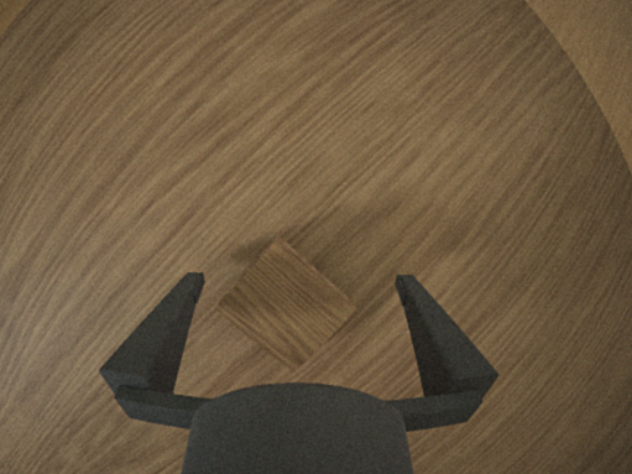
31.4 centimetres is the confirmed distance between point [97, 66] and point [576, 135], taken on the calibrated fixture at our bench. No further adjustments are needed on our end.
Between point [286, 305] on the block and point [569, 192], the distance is 19.9 centimetres.
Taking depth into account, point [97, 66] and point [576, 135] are 31.4 centimetres apart.
